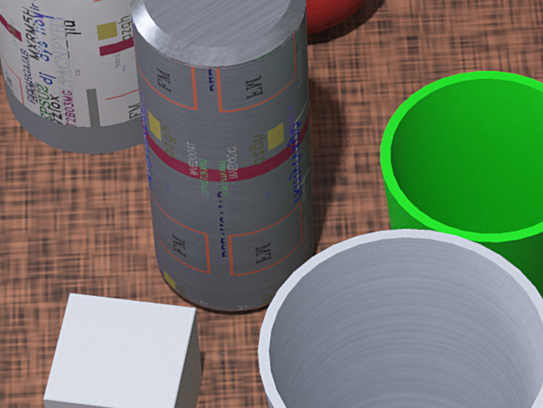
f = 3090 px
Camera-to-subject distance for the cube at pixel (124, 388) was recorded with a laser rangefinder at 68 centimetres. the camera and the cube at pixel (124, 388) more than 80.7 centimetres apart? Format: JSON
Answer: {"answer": false}
